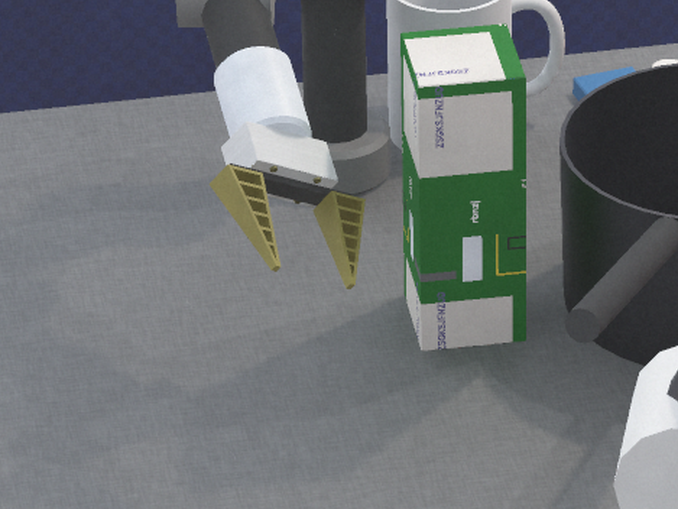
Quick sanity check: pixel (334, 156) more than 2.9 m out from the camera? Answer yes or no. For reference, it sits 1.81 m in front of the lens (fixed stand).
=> No.
